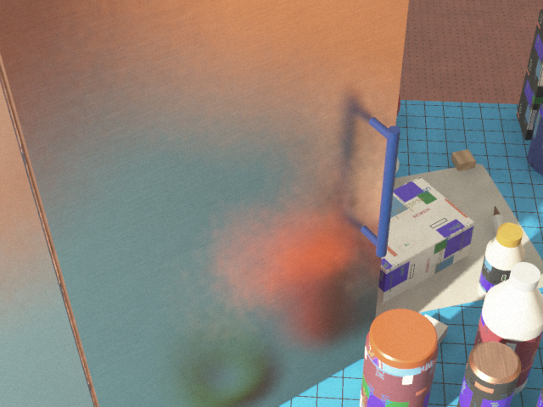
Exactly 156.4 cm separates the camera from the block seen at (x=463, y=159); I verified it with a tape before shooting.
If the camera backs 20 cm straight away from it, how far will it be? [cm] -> 176.4
